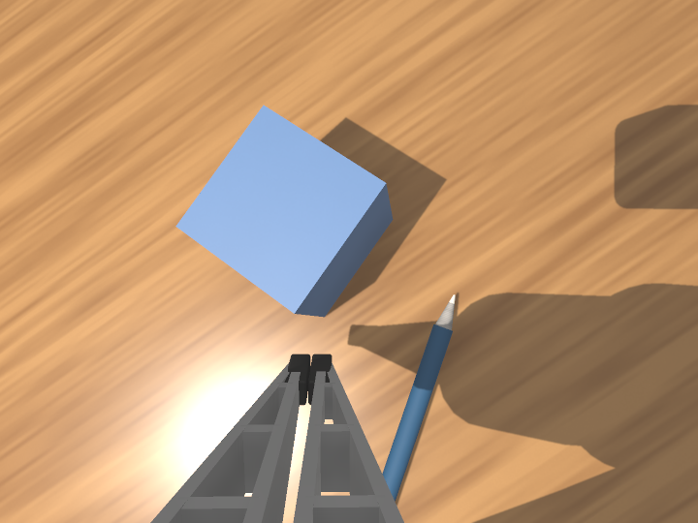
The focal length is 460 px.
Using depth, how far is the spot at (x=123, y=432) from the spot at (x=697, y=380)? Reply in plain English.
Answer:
Estimated: 23.8cm.
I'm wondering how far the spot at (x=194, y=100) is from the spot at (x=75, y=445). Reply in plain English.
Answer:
Around 16.9cm.
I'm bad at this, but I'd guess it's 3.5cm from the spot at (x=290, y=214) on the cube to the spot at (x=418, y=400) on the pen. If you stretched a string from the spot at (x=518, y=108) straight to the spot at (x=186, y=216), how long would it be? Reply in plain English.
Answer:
approx 14.6cm
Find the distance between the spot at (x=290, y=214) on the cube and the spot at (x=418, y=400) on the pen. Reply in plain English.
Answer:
Roughly 9cm.
